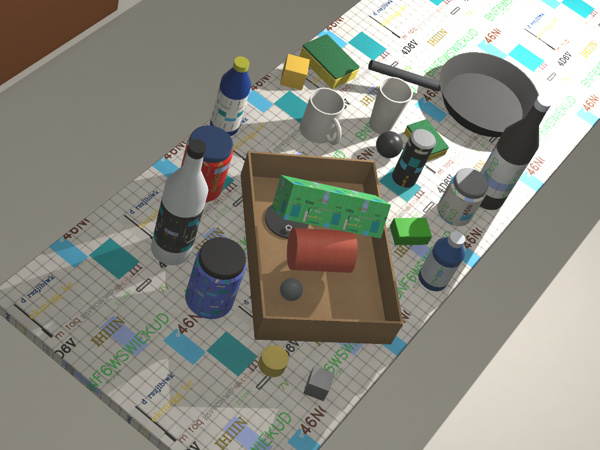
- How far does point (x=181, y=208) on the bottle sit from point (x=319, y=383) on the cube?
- Roughly 0.39 m.
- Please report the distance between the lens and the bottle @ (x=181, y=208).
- Roughly 1.93 m.
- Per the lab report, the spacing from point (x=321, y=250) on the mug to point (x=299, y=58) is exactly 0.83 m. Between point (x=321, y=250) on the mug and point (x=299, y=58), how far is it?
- 0.83 m.
